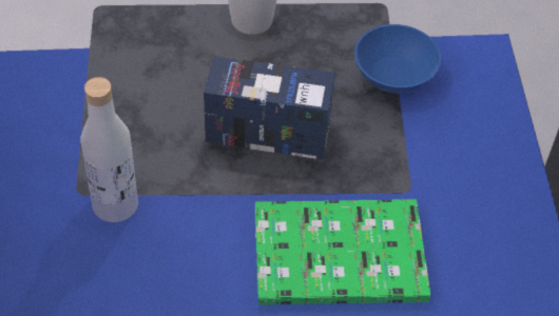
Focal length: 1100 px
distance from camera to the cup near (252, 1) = 1.55 m
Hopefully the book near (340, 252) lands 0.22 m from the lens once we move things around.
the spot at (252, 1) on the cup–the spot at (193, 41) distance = 0.12 m
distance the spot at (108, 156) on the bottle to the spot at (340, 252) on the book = 0.31 m
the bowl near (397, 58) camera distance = 1.59 m
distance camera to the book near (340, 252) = 1.38 m
